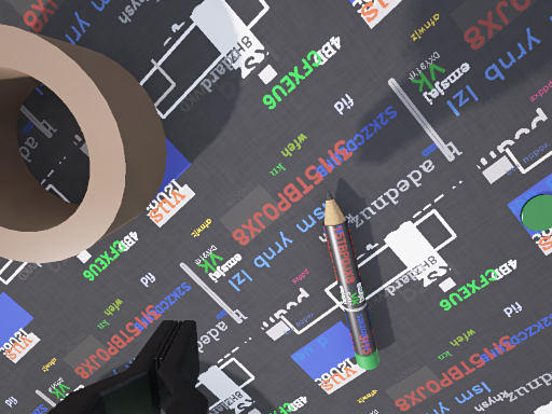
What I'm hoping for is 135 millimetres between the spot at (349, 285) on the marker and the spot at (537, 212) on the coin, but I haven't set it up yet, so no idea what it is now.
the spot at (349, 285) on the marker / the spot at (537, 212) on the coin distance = 113 millimetres
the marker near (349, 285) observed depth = 195 millimetres
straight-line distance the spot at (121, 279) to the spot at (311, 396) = 156 millimetres
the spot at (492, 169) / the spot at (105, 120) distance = 200 millimetres
